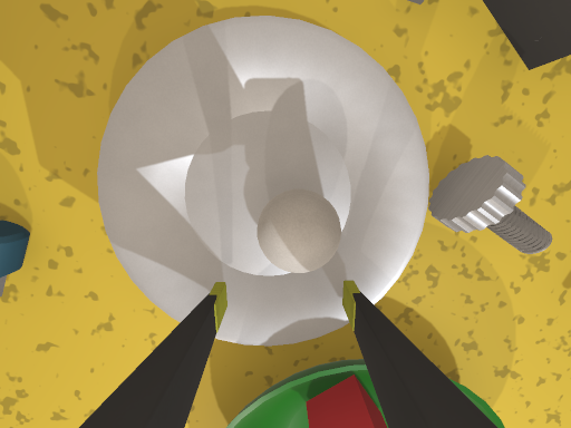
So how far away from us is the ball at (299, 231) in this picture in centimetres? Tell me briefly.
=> The ball at (299, 231) sits 9.6 cm from the camera.
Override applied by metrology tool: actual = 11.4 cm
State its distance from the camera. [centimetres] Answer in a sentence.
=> The camera is separated from the ball at (299, 231) by 11.4 cm.
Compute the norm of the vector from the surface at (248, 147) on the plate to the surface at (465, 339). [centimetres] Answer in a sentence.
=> In the real scene, the surface at (248, 147) on the plate and the surface at (465, 339) are separated by 22.1 cm, point to point.
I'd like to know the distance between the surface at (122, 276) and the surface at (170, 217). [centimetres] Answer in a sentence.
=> As the crow flies, the surface at (122, 276) to the surface at (170, 217) is 6.1 cm.
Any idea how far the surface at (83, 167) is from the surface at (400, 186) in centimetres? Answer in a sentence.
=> The segment joining the surface at (83, 167) and the surface at (400, 186) has a length of 19.9 cm.
